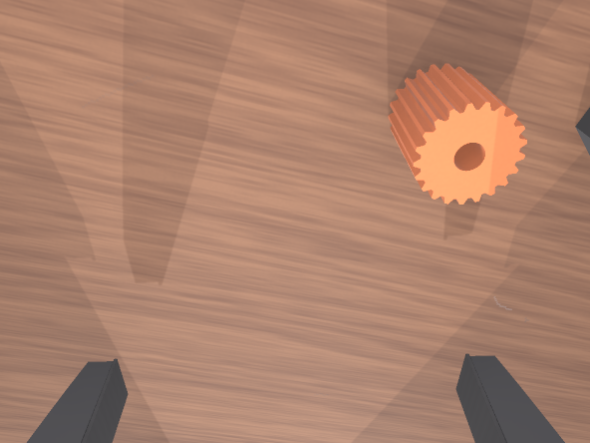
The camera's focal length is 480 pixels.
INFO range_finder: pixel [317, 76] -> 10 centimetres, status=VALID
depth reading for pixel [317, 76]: 10 centimetres
